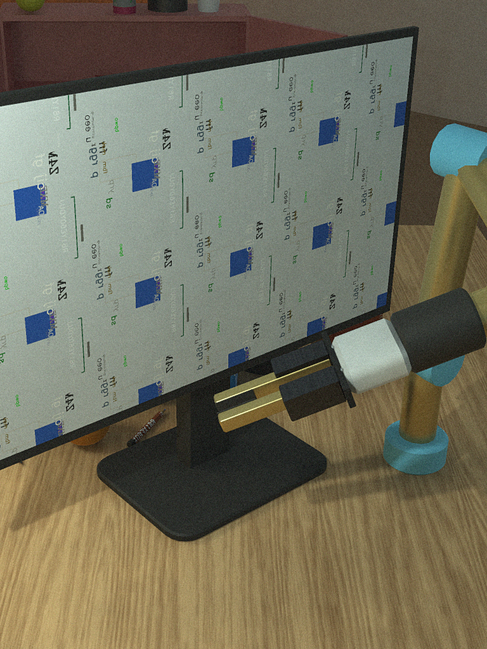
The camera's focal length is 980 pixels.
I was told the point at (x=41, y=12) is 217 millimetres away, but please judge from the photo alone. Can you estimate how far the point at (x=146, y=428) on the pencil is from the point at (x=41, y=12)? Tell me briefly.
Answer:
Around 1332 millimetres.
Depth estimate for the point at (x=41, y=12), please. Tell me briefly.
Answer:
Approximately 2162 millimetres.
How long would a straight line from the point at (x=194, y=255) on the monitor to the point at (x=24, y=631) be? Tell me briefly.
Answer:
380 millimetres or so.
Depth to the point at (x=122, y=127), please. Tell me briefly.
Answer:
About 844 millimetres from the camera.
